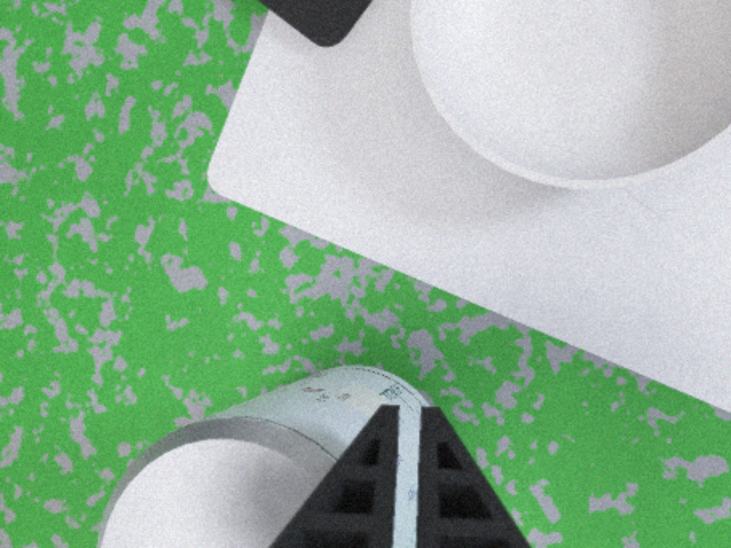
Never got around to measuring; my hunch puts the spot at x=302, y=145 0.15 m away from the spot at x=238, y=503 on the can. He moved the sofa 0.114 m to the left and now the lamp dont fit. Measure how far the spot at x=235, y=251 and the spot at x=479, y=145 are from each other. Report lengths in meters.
0.115 m

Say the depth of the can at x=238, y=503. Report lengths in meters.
0.143 m

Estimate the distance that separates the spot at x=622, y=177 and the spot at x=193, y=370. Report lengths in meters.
0.189 m

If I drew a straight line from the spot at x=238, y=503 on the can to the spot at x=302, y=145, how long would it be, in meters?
0.157 m

